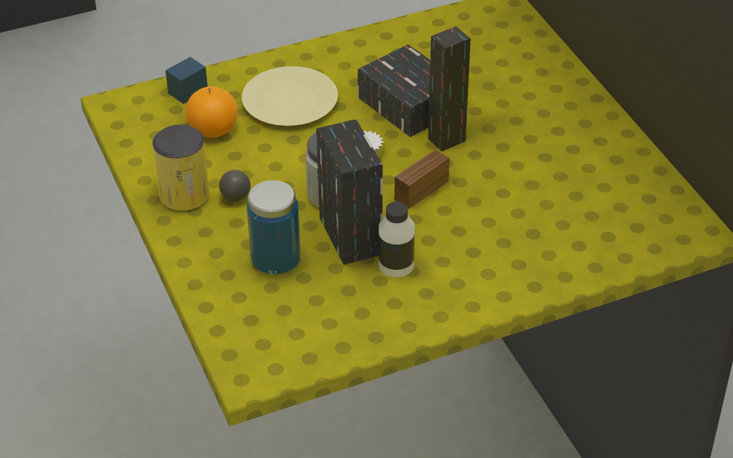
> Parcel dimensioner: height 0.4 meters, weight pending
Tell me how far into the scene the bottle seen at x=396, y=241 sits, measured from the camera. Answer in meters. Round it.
2.1 meters
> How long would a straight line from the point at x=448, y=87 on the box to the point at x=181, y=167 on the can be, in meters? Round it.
0.4 meters
